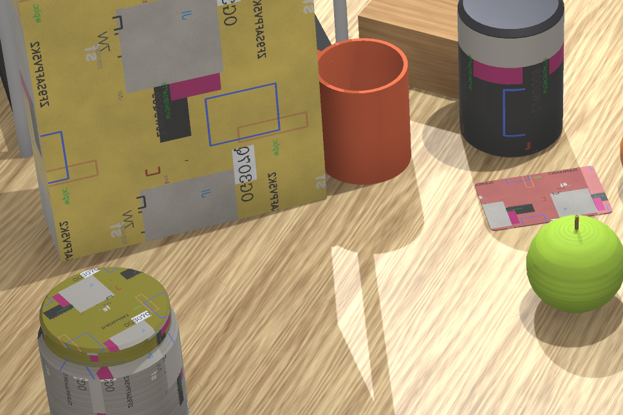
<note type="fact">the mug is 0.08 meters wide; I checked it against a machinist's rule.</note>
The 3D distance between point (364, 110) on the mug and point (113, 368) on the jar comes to 0.41 meters.
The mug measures 0.08 meters across.
